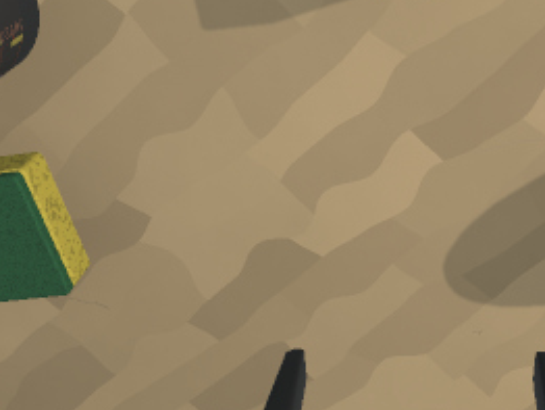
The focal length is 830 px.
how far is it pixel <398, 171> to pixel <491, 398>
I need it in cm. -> ~13.6 cm
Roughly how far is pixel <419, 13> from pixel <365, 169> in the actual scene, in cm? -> Close to 7.1 cm.
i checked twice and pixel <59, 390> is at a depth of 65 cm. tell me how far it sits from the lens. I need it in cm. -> The stated value is 65 cm.
